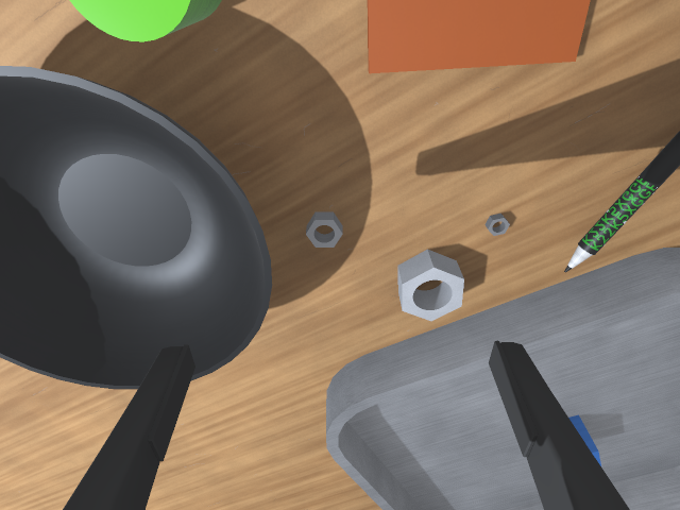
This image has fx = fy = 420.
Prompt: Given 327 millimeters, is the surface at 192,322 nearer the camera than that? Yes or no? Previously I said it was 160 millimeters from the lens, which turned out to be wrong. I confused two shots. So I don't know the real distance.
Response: yes

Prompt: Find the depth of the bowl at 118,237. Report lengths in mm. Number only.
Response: 216

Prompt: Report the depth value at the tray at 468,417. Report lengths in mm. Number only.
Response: 307

